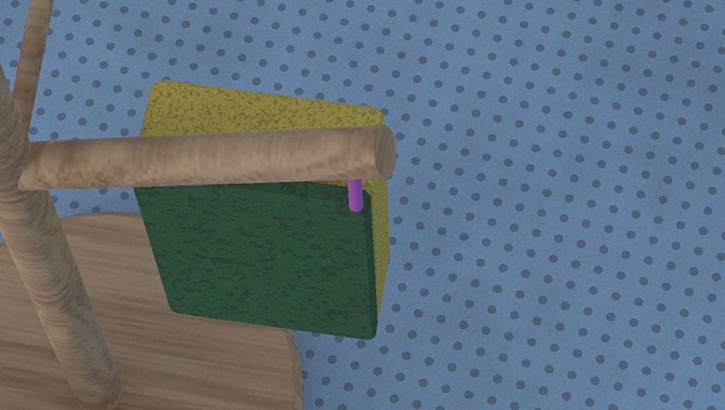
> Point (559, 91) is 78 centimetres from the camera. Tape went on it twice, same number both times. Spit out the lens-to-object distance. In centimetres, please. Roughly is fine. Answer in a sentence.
It's 78 centimetres away.
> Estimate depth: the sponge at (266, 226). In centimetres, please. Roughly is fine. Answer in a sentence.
The camera is 55 centimetres from the sponge at (266, 226).
